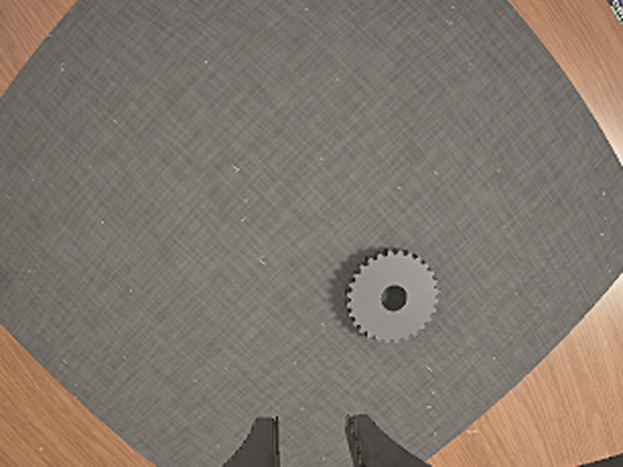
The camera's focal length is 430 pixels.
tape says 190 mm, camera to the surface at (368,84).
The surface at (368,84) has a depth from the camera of 190 mm.
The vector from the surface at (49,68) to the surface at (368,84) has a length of 156 mm.
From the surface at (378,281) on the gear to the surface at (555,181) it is 110 mm.
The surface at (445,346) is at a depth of 211 mm.
